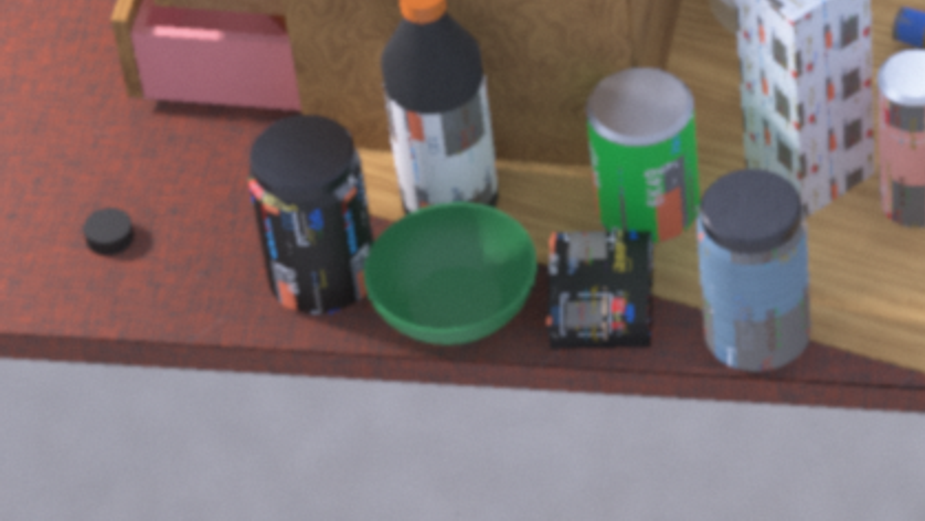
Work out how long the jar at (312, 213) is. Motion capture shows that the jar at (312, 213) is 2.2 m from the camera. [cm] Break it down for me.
Depth ≈ 220.0 cm, as given
Edge pixels: (296, 115), (328, 311)
Size in pixels = √((328 - 296)² + (311 - 115)²) = 199 px
Focal length ≈ 3960 px
Real size = depth · size in pixels / focal length = 220.0 · 199 / 3960 = 11.1 cm
